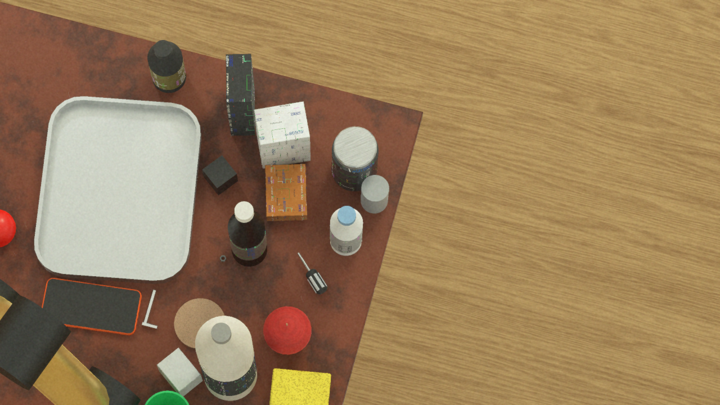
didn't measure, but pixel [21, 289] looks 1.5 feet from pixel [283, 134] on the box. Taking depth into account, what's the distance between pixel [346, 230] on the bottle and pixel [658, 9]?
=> 4.6 feet.
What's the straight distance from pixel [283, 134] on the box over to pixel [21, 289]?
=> 1.7 feet.
